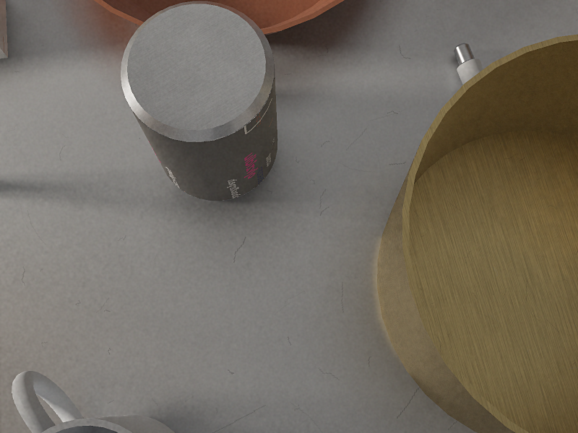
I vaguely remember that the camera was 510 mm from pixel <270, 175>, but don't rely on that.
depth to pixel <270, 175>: 437 mm.
